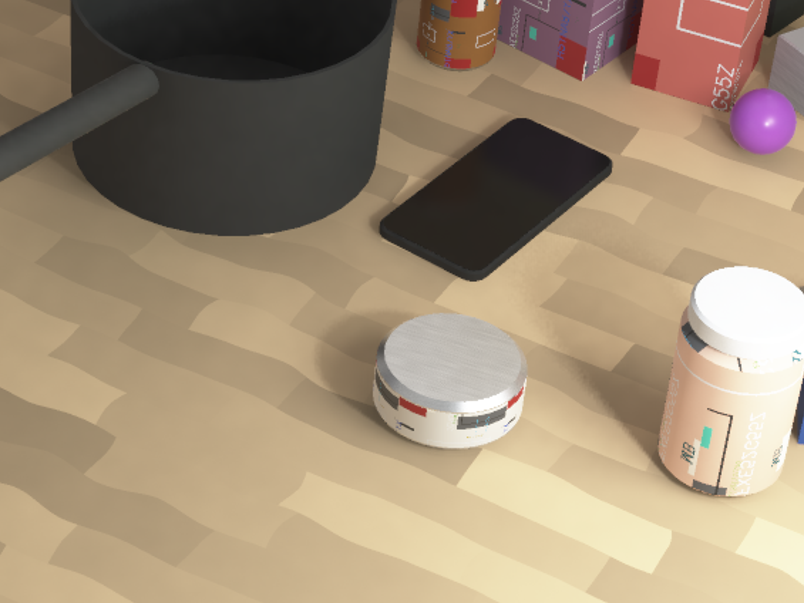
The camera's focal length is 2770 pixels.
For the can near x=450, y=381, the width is 0.08 meters.
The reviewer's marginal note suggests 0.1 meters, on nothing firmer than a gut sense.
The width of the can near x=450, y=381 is 0.08 meters.
